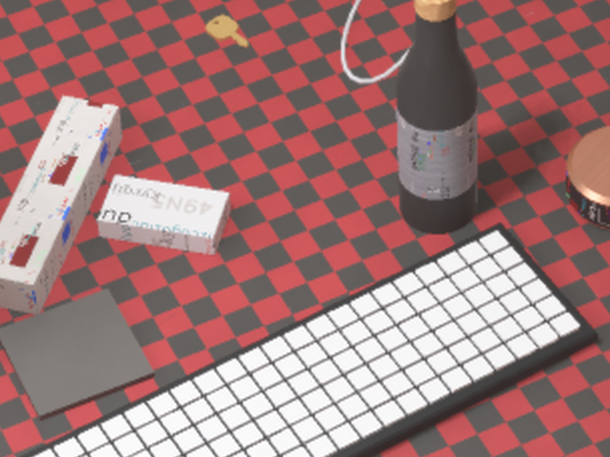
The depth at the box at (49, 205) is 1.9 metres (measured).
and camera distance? 1.9 metres
